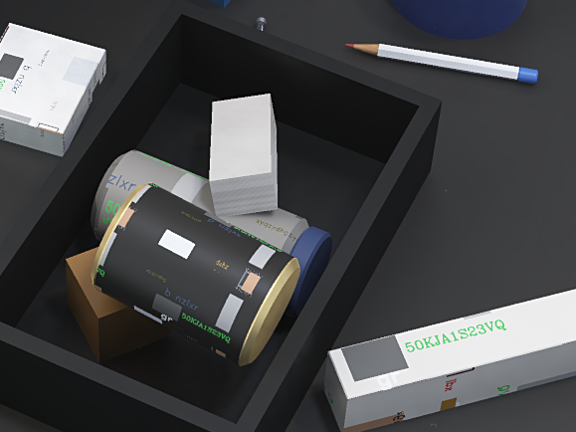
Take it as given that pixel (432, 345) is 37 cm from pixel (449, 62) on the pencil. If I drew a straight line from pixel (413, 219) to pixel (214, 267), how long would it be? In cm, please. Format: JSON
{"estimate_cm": 31}
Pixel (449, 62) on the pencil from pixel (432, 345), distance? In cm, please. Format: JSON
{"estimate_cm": 37}
